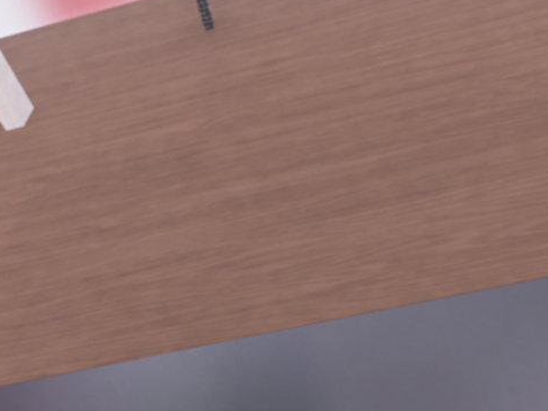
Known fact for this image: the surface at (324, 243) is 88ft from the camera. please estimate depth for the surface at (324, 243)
It looks closer to 5.2ft, so I'd double-check that 88ft.
